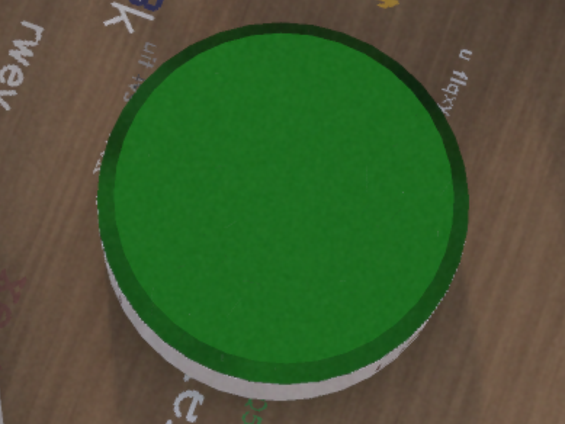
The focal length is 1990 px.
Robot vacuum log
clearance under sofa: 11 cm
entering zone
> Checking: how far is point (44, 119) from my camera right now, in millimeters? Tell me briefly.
The distance between the lens and point (44, 119) is 489 mm.
